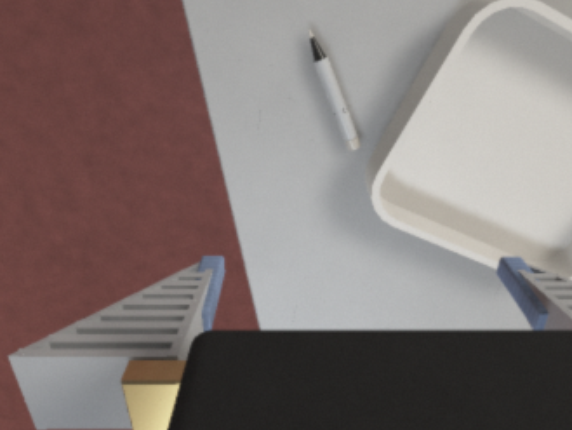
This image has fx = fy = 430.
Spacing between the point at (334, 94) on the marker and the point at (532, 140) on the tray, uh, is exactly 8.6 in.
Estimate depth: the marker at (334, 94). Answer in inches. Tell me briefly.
The depth of the marker at (334, 94) is 16.1 in.
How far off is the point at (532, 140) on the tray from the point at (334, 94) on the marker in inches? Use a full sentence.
As the crow flies, the point at (334, 94) on the marker to the point at (532, 140) on the tray is 8.6 in.
